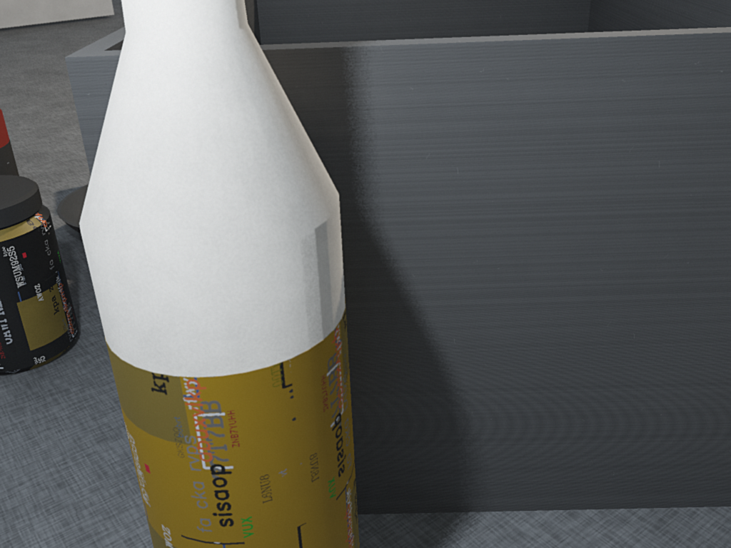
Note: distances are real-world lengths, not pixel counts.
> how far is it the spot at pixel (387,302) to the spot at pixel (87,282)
Roughly 37 centimetres in a straight line.
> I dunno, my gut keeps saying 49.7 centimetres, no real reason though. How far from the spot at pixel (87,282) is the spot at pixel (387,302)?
~37 centimetres
